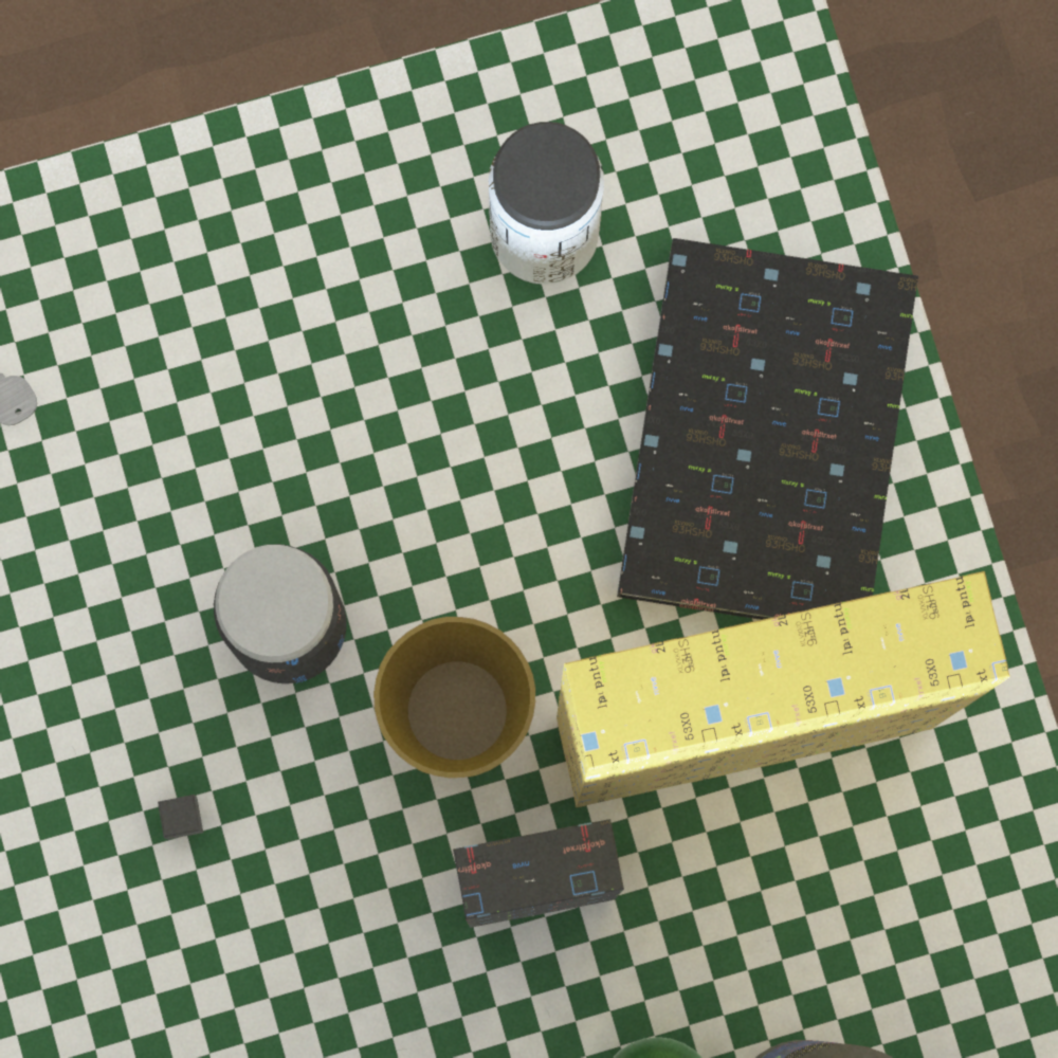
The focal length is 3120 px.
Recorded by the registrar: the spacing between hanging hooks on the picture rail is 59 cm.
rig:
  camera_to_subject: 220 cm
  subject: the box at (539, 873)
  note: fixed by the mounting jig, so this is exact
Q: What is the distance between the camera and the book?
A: 245 cm
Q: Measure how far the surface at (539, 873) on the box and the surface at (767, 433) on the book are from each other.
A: 44 cm
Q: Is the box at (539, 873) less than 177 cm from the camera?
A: no
